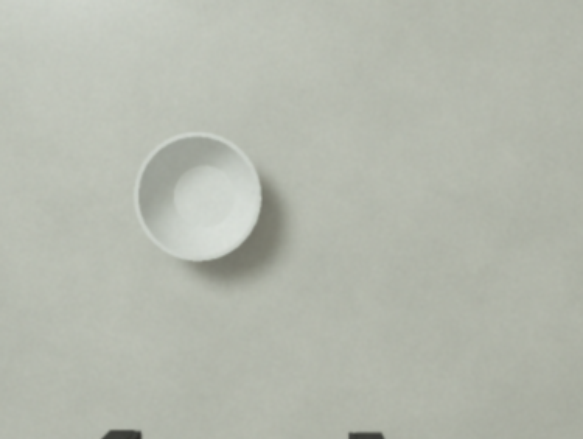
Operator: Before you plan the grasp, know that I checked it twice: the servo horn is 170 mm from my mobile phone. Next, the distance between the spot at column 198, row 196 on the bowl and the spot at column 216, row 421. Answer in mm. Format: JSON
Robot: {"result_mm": 178}
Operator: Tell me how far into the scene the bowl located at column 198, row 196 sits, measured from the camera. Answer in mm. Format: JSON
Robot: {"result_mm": 424}
